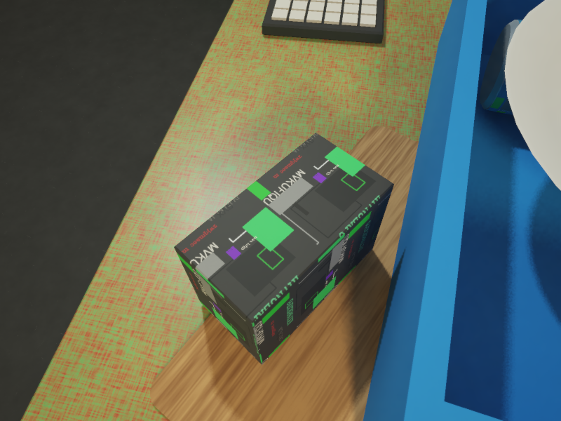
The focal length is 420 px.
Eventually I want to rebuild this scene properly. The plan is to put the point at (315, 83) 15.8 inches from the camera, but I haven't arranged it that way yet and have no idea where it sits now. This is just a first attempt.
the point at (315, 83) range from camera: 16.5 inches
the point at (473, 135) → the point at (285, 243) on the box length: 9.2 inches
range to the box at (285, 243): 8.8 inches
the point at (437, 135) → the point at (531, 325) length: 5.6 inches
